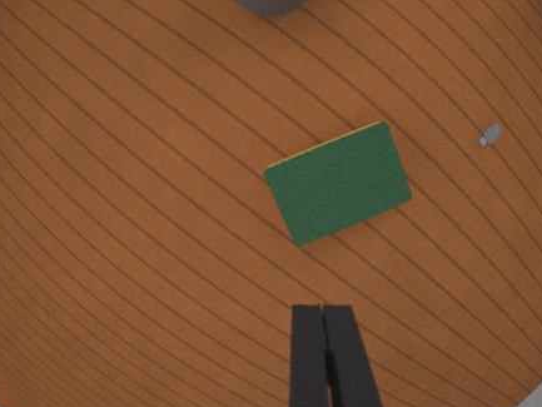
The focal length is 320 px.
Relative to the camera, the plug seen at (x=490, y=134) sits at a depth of 262 mm.
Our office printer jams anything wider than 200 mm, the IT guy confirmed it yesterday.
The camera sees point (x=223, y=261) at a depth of 313 mm.
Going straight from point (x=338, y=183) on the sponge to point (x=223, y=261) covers 137 mm.
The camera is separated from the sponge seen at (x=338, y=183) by 258 mm.
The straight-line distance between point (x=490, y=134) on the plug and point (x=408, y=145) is 90 mm.
